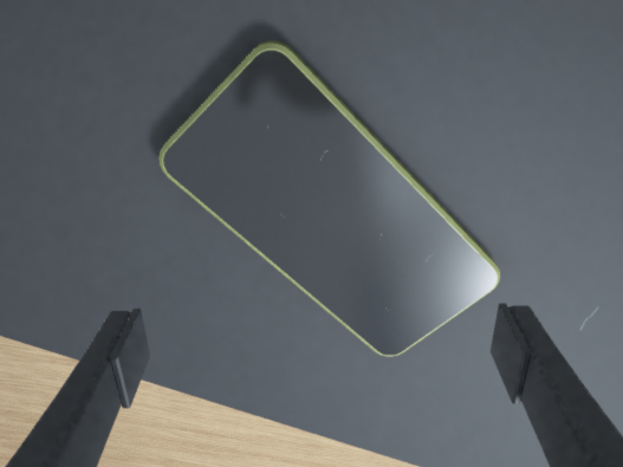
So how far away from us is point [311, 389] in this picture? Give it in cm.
27.3 cm

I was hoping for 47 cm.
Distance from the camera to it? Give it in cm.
27.3 cm

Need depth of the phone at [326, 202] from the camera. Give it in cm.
21.4 cm

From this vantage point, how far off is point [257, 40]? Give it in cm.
19.2 cm

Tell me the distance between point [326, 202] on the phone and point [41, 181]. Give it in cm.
11.6 cm

